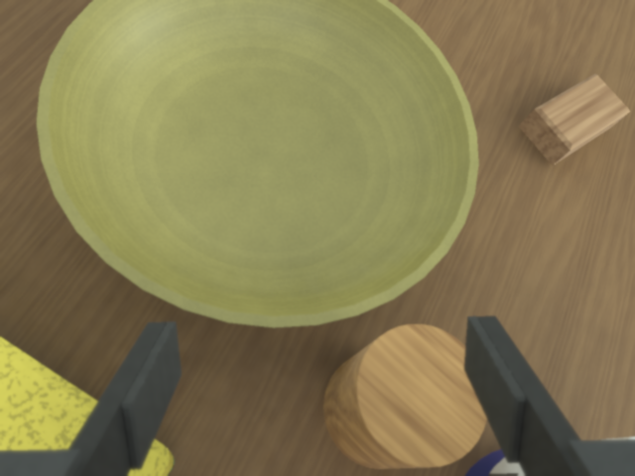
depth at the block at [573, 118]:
0.215 metres
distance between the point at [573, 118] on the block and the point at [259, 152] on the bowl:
0.123 metres
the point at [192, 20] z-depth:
0.196 metres
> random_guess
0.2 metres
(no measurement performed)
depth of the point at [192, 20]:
0.196 metres
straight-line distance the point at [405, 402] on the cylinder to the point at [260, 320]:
0.042 metres
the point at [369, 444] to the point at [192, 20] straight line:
0.152 metres
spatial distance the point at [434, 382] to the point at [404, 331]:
0.014 metres
